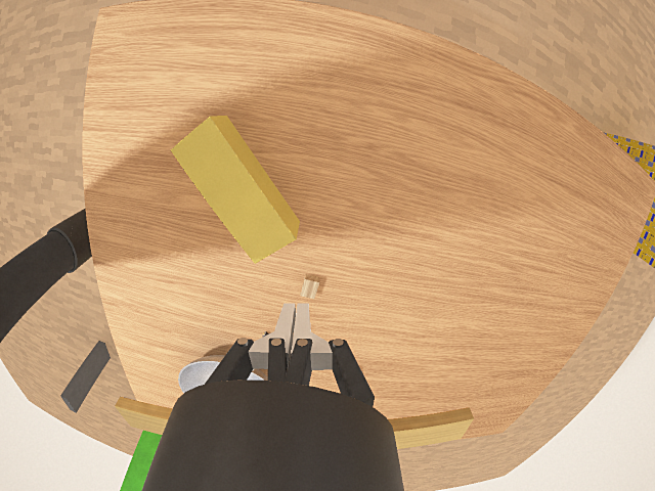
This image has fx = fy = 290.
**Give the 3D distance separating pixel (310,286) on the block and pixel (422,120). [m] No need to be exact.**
0.26m

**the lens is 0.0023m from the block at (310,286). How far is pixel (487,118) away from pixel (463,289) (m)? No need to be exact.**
0.26m

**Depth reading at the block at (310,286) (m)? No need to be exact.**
About 0.4m, going by the photo. Is 0.0023m a typo?

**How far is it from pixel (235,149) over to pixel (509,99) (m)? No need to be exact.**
0.35m

